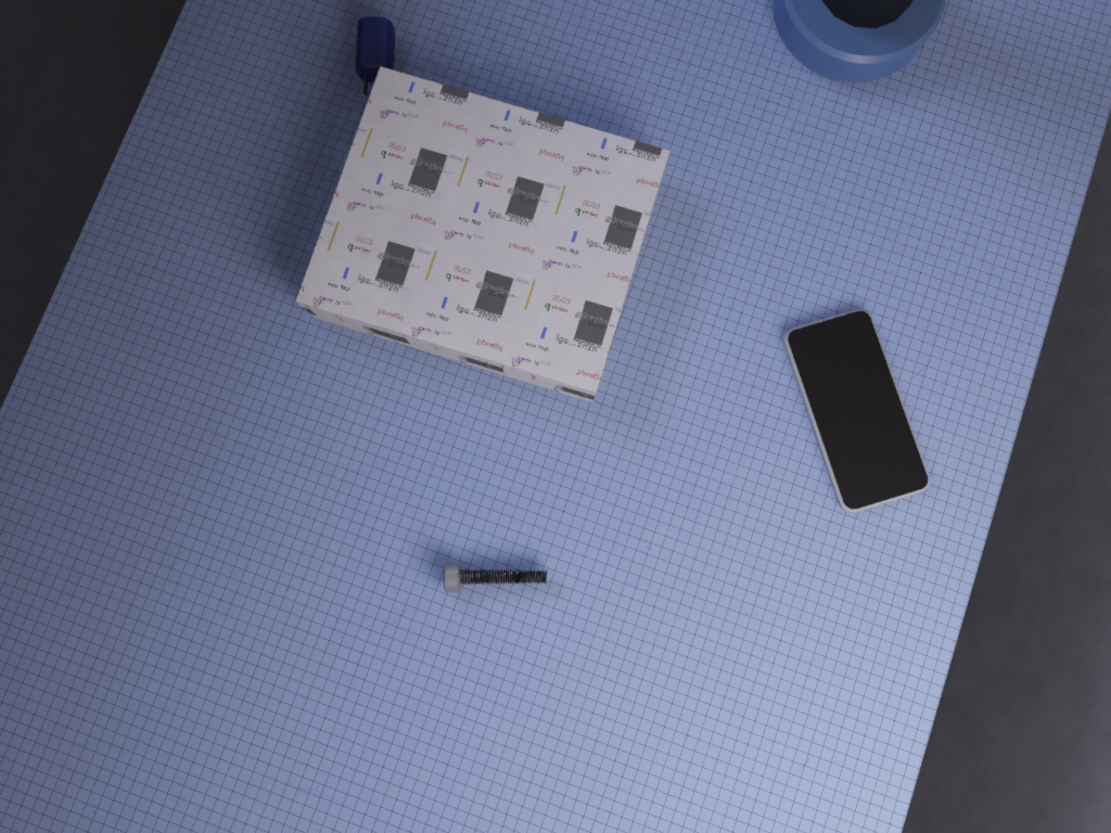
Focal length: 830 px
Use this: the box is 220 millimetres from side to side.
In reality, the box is 220 millimetres wide.
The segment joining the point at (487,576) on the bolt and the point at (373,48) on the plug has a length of 408 millimetres.
